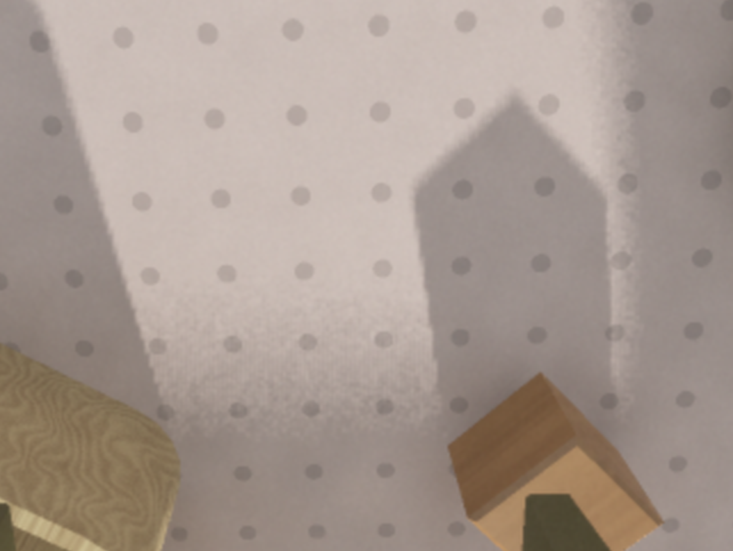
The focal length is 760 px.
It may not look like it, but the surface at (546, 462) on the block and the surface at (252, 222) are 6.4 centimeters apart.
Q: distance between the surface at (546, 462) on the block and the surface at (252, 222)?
6.4 centimeters, going by the figure you gave.
